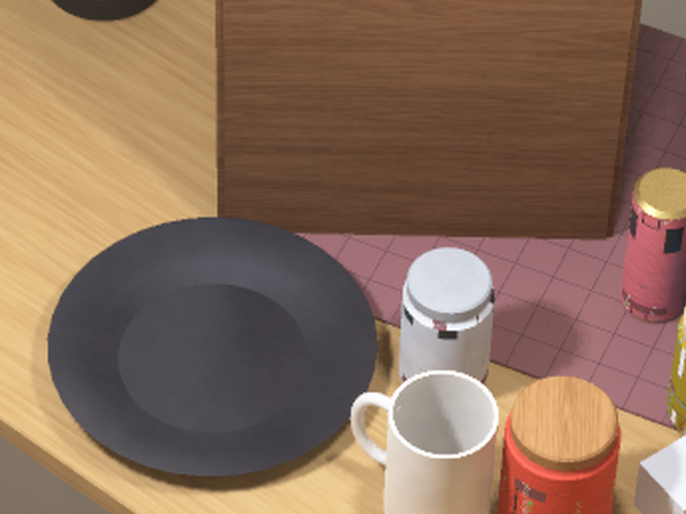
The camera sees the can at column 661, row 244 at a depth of 8.9ft.
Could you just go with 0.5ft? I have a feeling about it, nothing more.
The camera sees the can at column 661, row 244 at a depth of 8.9ft.
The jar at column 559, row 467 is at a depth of 8.4ft.
